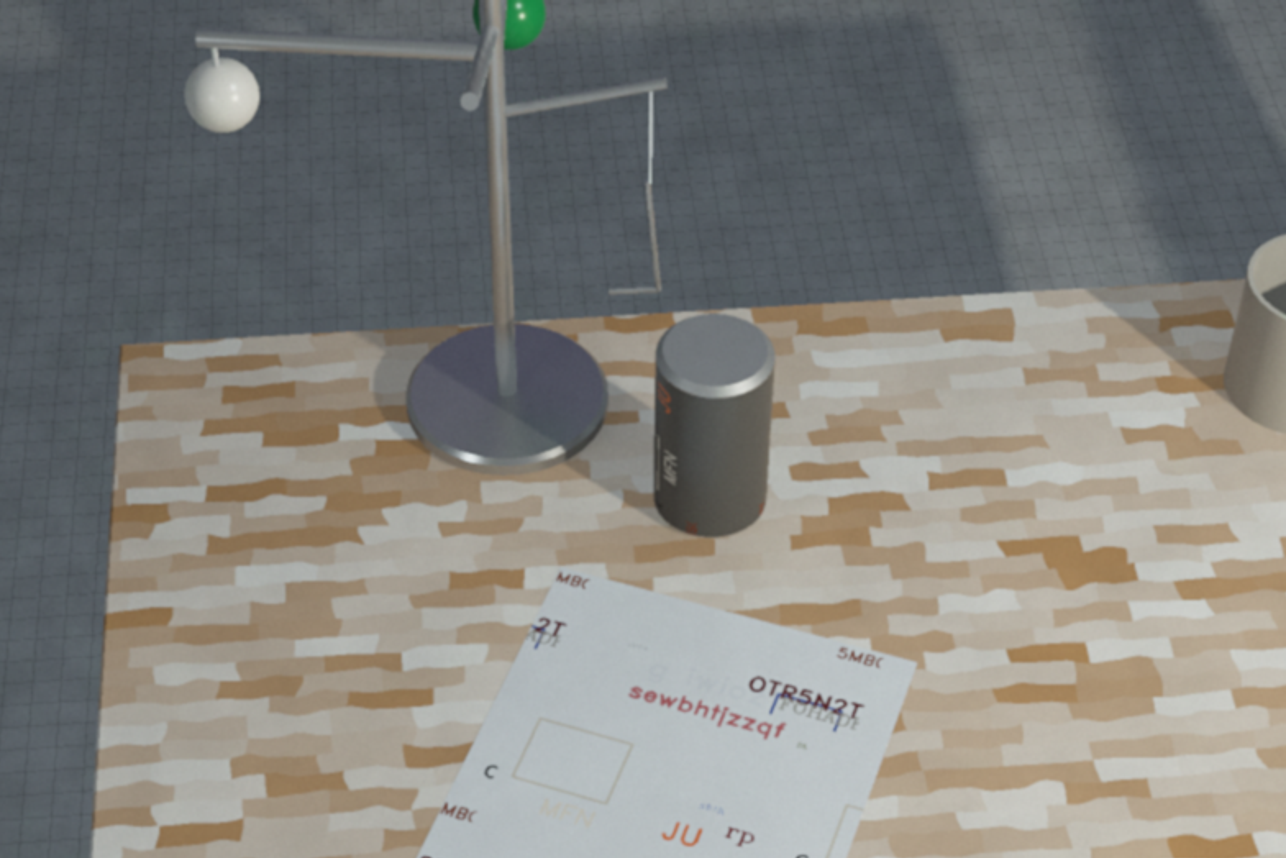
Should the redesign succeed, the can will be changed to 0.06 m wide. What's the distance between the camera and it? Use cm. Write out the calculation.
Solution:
Physical size ~ 6.4 cm
Edge pixels: (655, 424), (770, 426)
Apparent size = sqrt((770 - 655)**2 + (426 - 424)**2) = 115 px
Focal length ~ 2670 px
Depth = focal length * physical size / apparent size = 2670 * 6.4 / 115 = 148.6 cm
